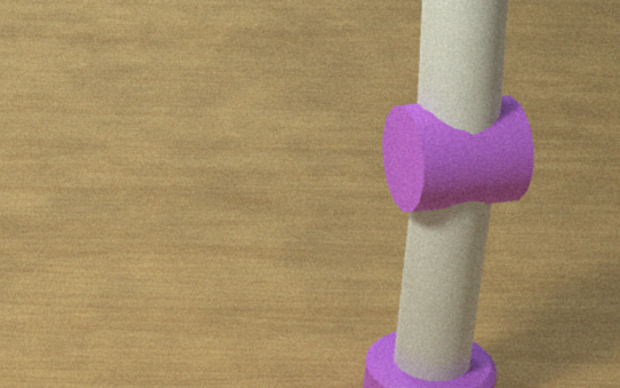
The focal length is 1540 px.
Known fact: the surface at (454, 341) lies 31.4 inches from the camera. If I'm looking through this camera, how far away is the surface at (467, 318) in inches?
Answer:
Roughly 31.3 inches
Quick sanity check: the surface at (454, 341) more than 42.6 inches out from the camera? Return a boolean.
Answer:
False
